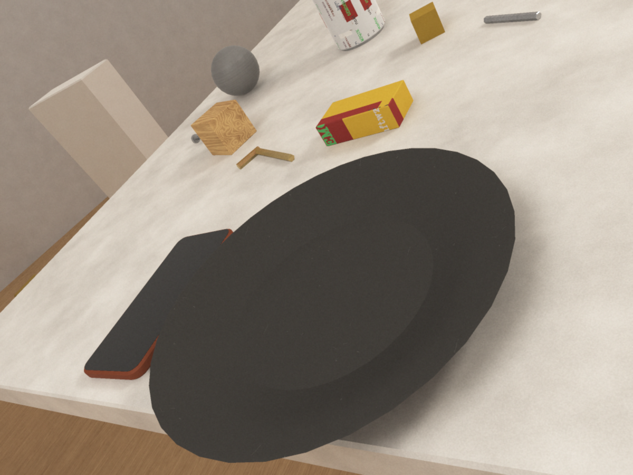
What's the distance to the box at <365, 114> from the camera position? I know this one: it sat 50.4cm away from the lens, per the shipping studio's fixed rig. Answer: 50.4cm.
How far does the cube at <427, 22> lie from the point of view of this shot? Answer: 61.7cm.
